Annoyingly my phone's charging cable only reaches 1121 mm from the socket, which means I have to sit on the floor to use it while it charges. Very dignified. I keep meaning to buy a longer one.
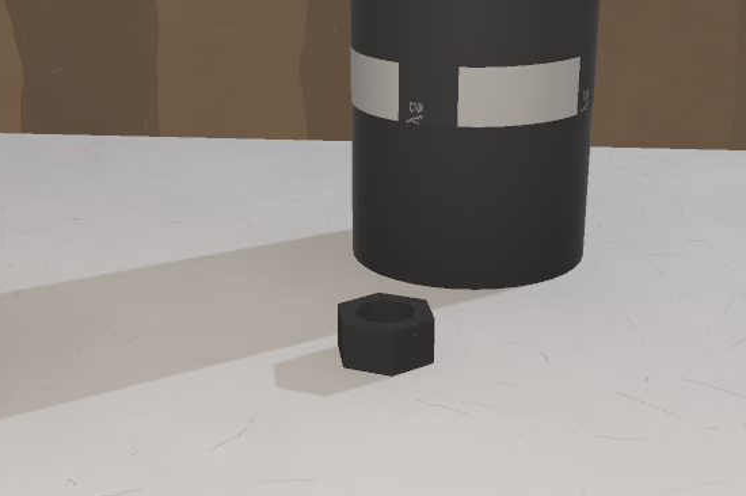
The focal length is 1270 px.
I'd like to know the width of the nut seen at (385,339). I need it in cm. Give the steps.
Distance ≈ 26.2 cm
Endpoints: (338, 334), (433, 334)
Span in the image = 433 - 338 = 95 px
Real span = distance × span in the image / focal length = 26.2 × 95 / 1270 = 2.0 cm
